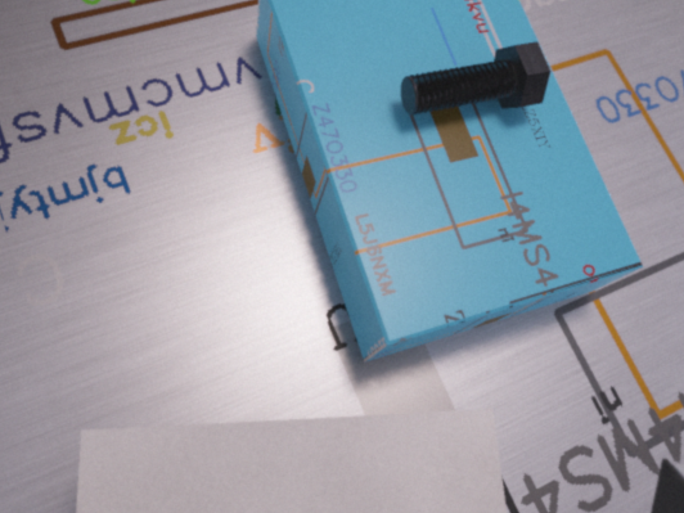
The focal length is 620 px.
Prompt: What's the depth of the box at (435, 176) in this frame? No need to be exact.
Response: Somewhere near 0.16 metres.

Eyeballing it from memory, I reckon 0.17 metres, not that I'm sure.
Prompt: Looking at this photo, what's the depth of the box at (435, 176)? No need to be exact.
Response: Estimated at 0.16 metres.

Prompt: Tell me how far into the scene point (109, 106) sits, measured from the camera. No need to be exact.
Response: Depth: 0.18 metres.

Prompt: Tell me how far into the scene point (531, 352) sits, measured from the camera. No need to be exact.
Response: Estimated at 0.18 metres.

